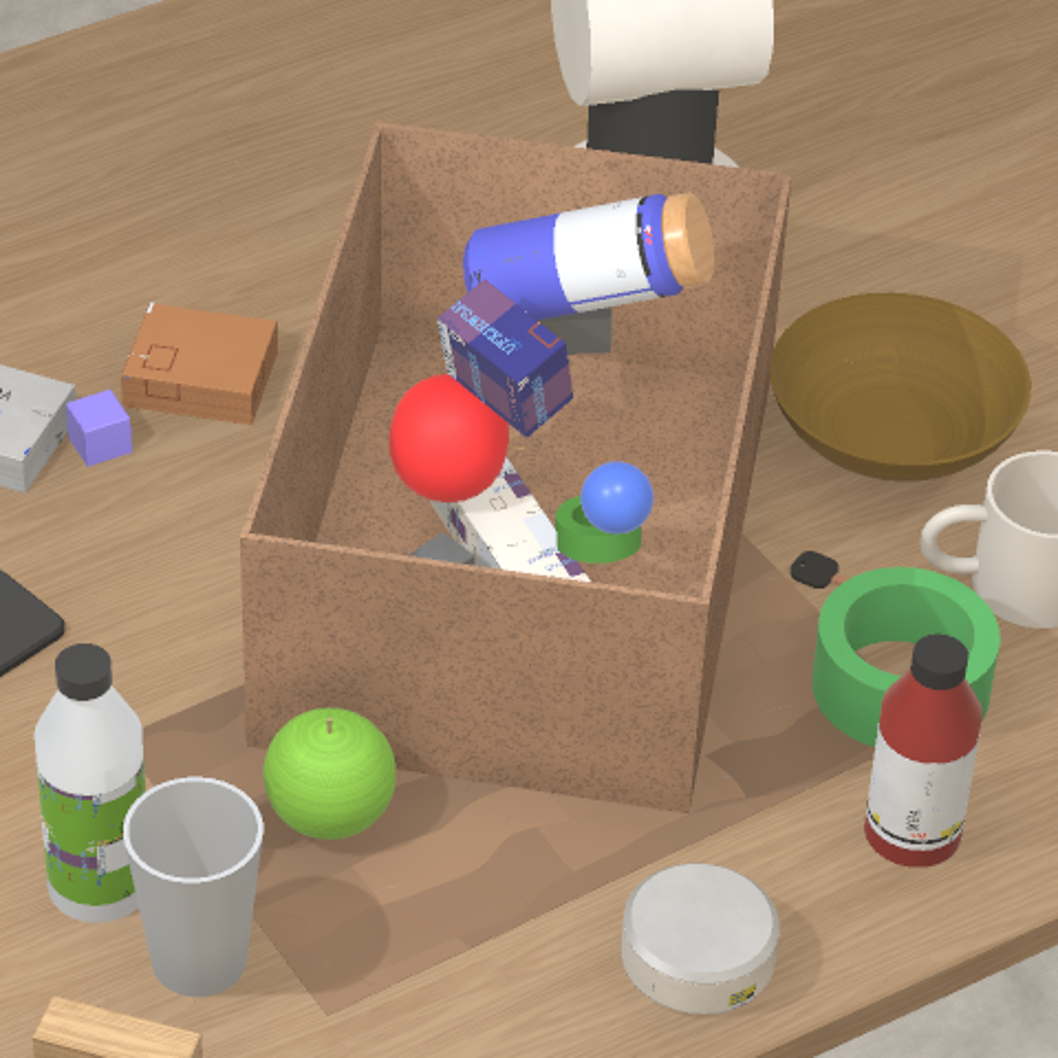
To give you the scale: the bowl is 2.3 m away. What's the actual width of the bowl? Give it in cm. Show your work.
Distance = 230.0 cm (from the question)
Opposite edges: (774, 387), (1030, 387)
Size in pixels = 1030 - 774 = 256 px
Focal length ~ 3670 px
Physical size = distance * size in pixels / focal length = 230.0 * 256 / 3670 = 16.0 cm
